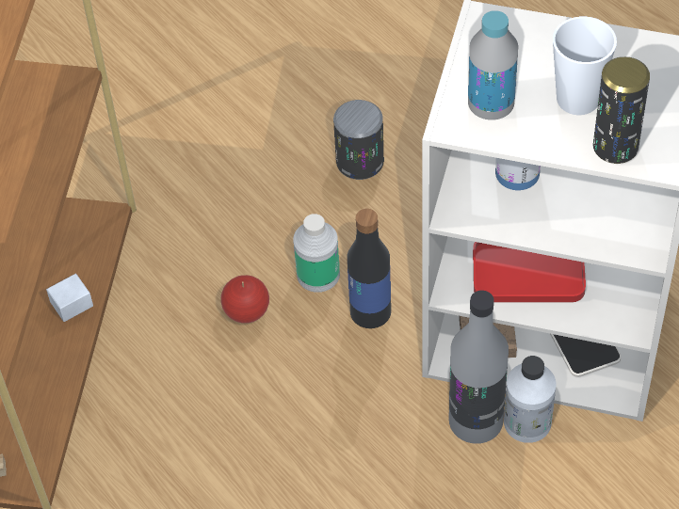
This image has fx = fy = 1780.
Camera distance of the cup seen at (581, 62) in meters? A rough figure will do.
The depth of the cup seen at (581, 62) is 2 meters.

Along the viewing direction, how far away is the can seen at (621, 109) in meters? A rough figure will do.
The camera is separated from the can seen at (621, 109) by 2 meters.

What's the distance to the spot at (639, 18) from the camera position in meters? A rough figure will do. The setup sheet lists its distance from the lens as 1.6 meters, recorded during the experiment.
The range from the camera to the spot at (639, 18) is 1.6 meters.

